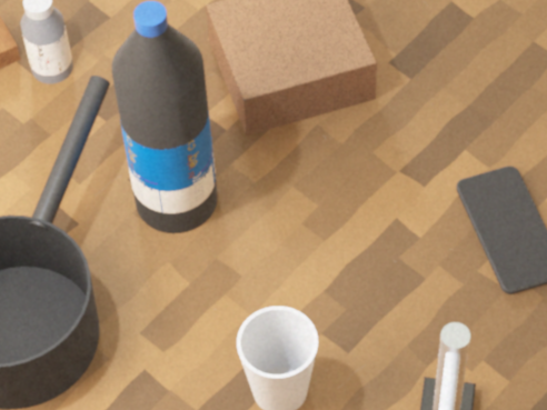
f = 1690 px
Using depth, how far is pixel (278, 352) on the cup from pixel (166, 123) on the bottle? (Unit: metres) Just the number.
0.25
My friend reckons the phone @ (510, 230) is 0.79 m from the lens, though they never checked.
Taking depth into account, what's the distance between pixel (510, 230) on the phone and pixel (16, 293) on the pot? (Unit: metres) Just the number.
0.52
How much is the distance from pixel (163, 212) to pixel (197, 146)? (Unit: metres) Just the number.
0.11
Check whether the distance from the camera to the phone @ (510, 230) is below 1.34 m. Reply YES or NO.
NO.
